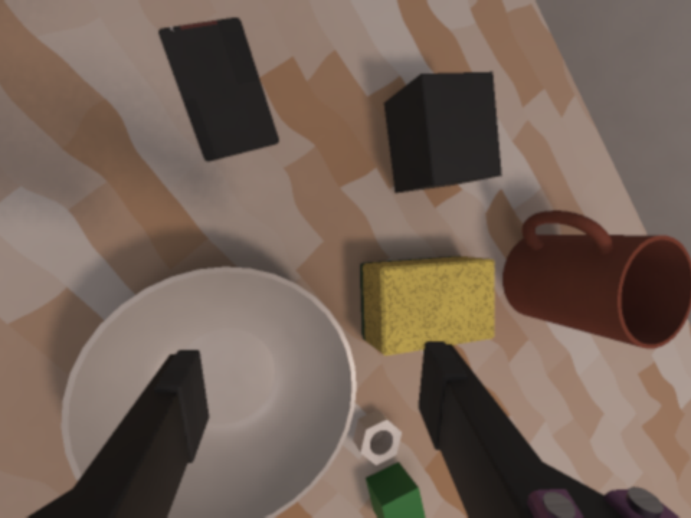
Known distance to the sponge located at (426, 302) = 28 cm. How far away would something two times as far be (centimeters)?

56 cm.

